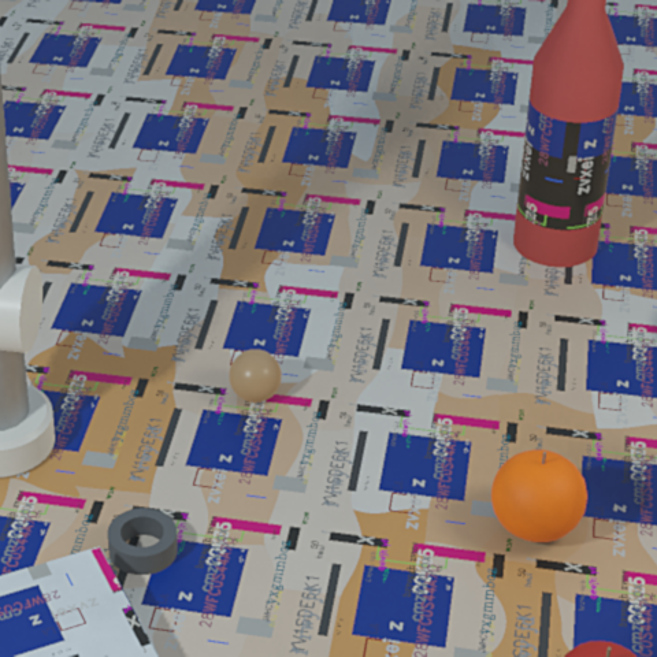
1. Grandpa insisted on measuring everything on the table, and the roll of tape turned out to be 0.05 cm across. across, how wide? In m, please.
About 0.05 m, going by the photo. Is 0.05 cm a typo?
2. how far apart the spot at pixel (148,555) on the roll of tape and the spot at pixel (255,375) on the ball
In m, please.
~0.2 m
